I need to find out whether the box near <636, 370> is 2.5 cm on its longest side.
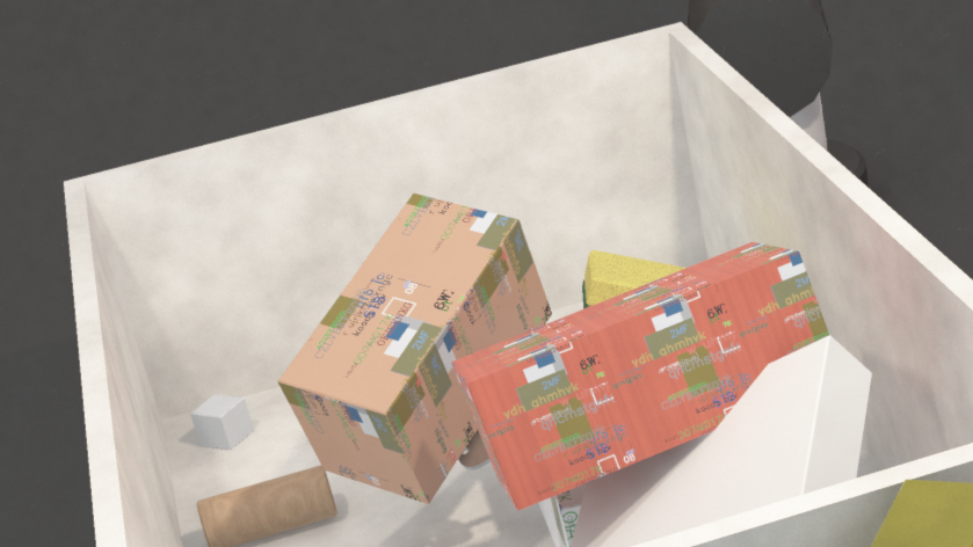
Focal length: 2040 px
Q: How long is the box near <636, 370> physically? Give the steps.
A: Depth: about 92.0 cm
Opposite edges: (482, 437), (817, 303)
Apparent size = sqrt((817 - 482)^2 + (437 - 303)^2) = 361 px
True size = depth * apparent size / focal length = 92.0 * 361 / 2040 = 16.3 cm
